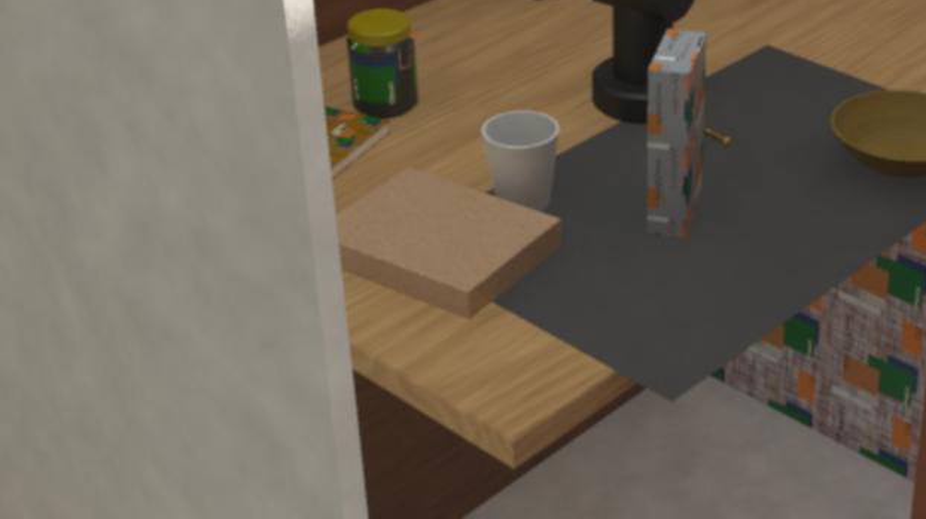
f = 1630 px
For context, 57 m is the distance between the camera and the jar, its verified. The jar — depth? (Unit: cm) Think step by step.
57 m can't be right, so I'll go by the picture.
Physical size ≈ 7.0 cm
Endpoints: (348, 66), (416, 61)
Size in the image = √((416 - 348)² + (66 - 61)²) = 68 px
Depth = focal length · physical size / size in the image = 1630 · 7.0 / 68 = 167.8 cm
